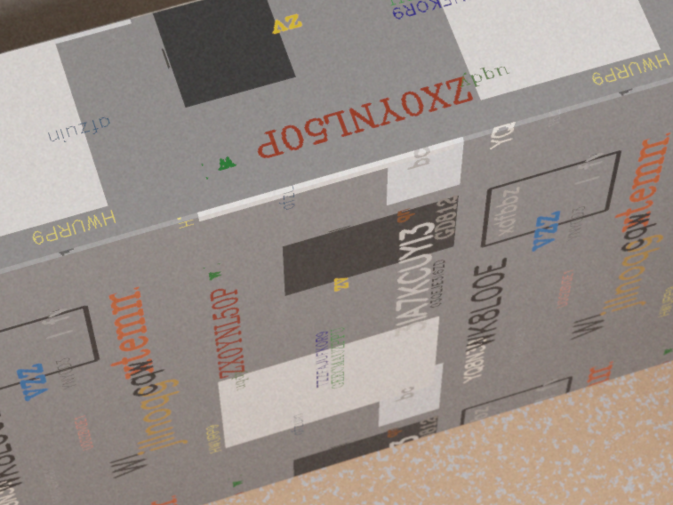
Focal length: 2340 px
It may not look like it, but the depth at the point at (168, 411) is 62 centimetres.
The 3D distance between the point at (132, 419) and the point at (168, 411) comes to 1 centimetre.
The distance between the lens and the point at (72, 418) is 60.5 centimetres.
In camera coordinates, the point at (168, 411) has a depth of 62 centimetres.
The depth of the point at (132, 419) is 61.7 centimetres.
